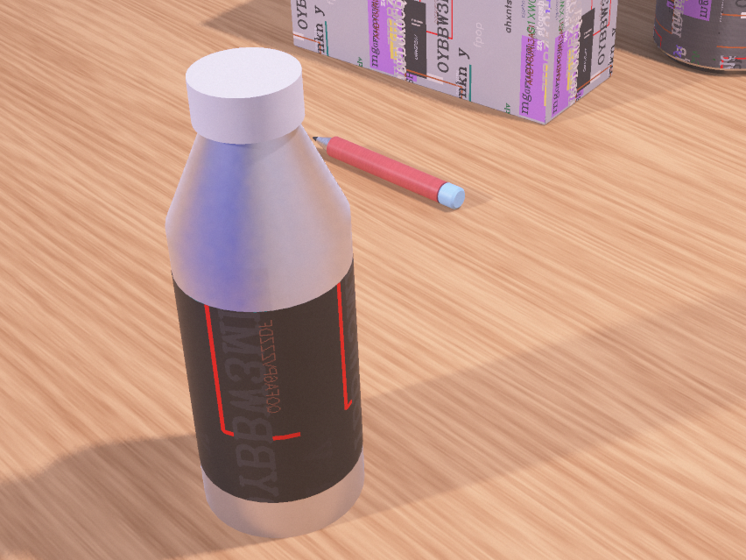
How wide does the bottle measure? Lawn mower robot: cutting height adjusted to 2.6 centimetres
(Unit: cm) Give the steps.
Distance from the camera: about 35.4 cm
Edges: (176, 305), (353, 279)
Span in pixels = sqrt((353 - 176)^2 + (305 - 279)^2) = 179 px
Focal length: about 1260 px
Actual span = distance from the camera * span in pixels / focal length = 35.4 * 179 / 1260 = 5.0 cm
